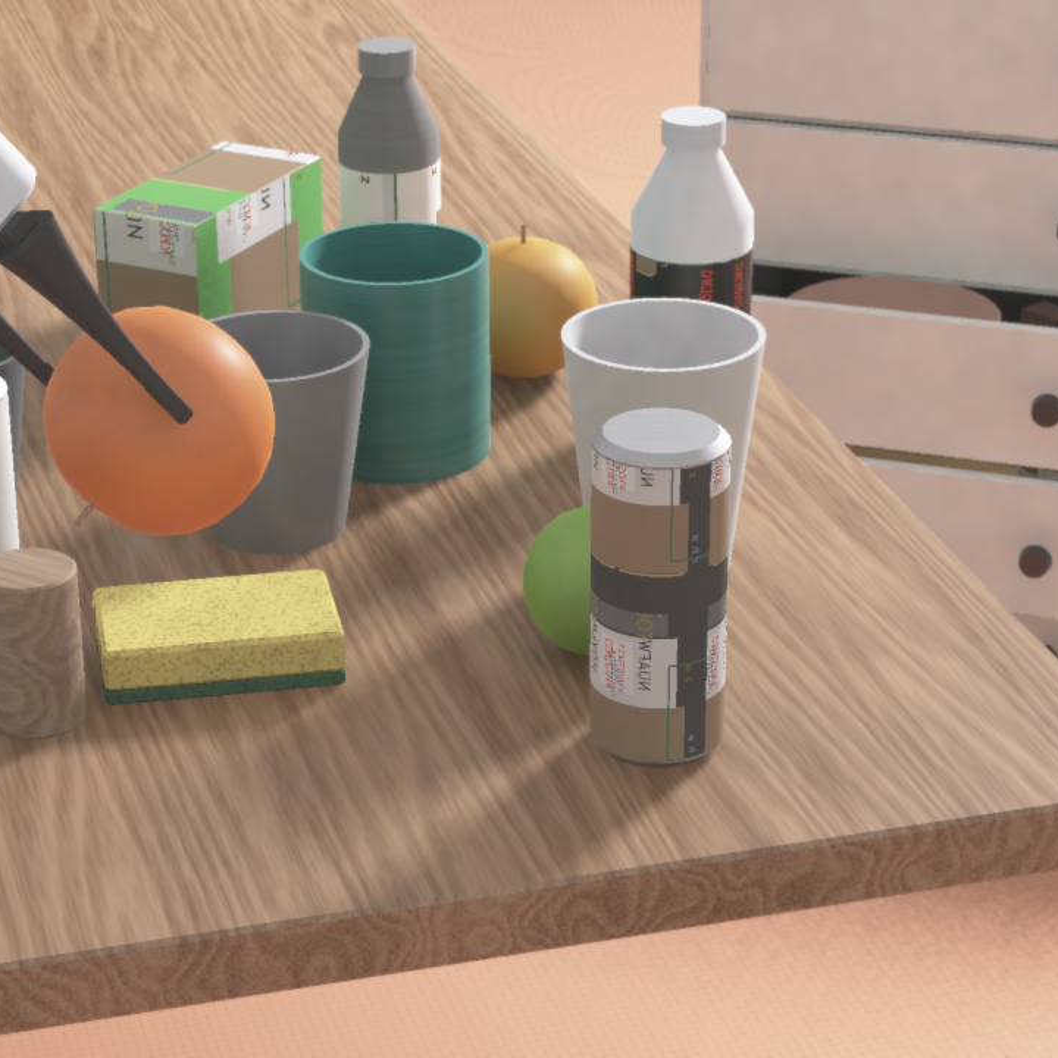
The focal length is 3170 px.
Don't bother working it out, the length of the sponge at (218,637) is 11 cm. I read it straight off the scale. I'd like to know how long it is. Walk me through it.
Real span ≈ 11.0 cm (your figure)
No estimate is needed, so the answer is 11.0 cm.
